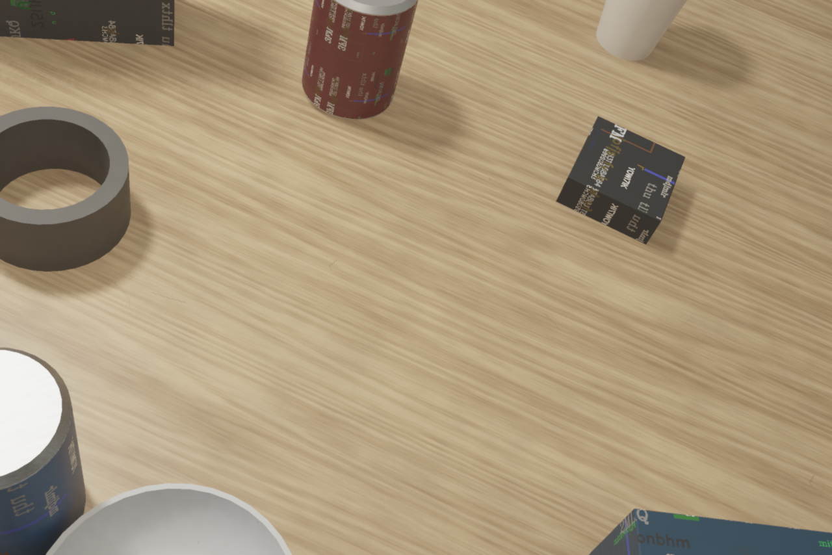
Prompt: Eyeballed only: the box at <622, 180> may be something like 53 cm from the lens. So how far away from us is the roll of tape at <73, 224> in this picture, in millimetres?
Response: about 579 millimetres

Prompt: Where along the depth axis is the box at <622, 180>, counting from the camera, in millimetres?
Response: about 725 millimetres

